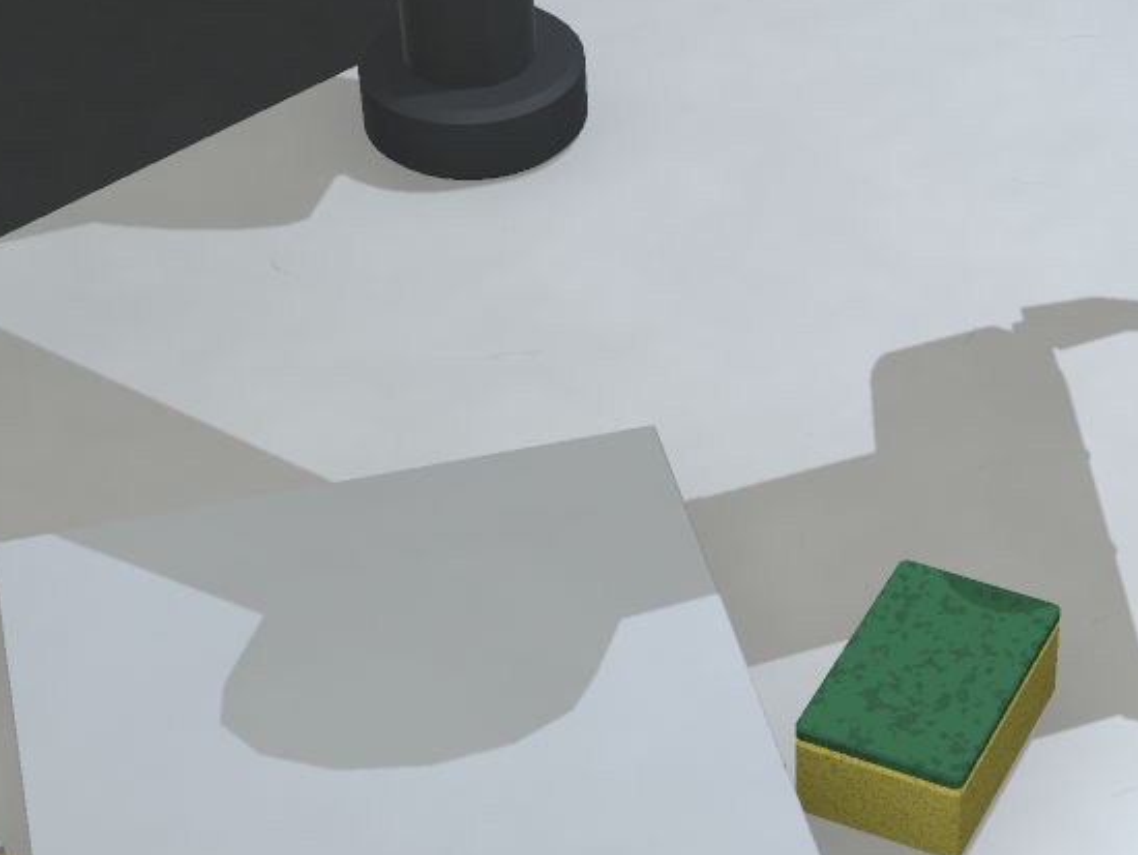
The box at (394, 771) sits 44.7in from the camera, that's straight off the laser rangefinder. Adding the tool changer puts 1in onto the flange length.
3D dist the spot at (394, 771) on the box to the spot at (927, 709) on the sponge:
7.6in.
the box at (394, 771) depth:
44.7in.
